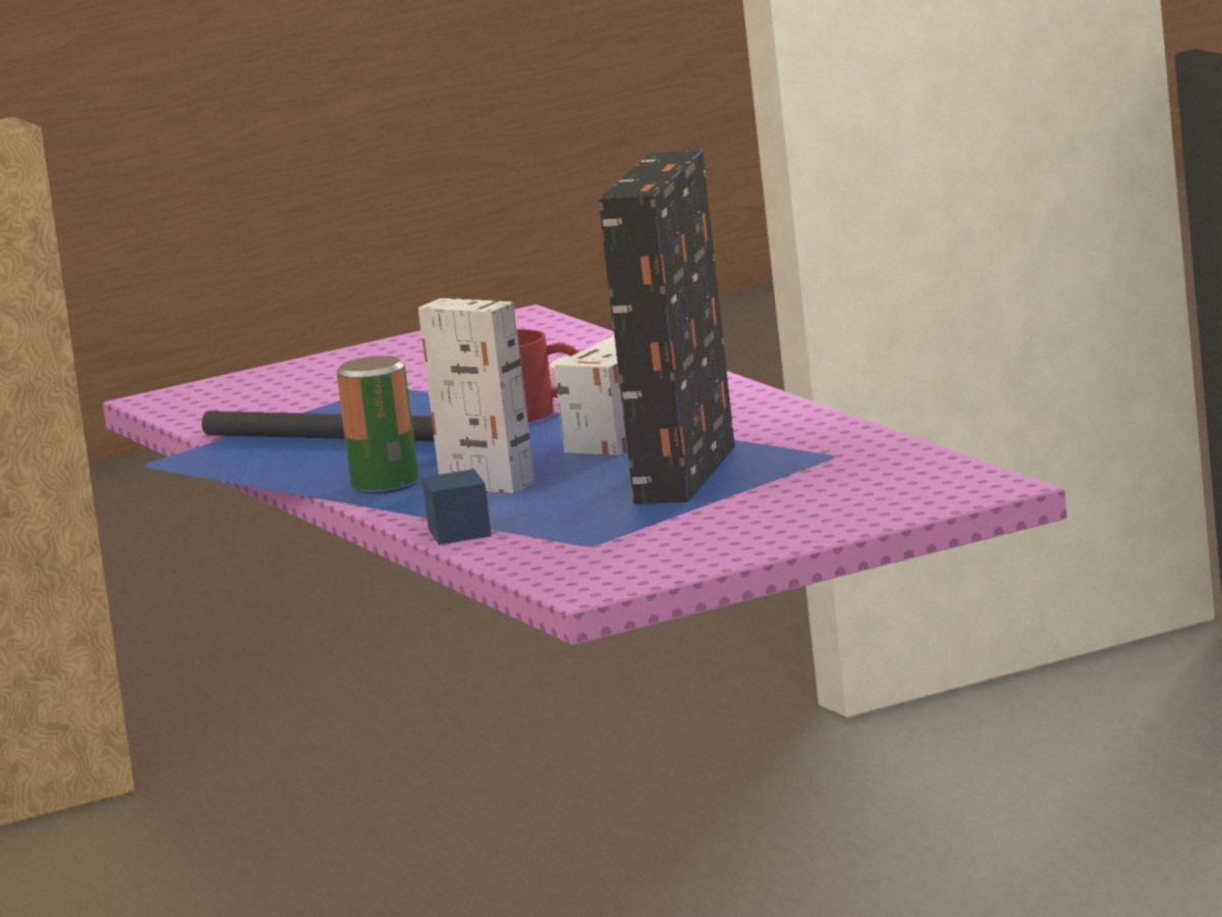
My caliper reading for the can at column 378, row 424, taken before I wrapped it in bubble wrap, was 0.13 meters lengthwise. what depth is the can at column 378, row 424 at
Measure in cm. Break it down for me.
Physical size = 13.0 cm (given)
Edges: (369, 357), (386, 493)
Size in pixels = √((386 − 369)² + (493 − 357)²) = 137 px
Focal length ≈ 5540 px
Distance from the camera = focal length × physical size / size in pixels = 5540 × 13.0 / 137 = 525.7 cm
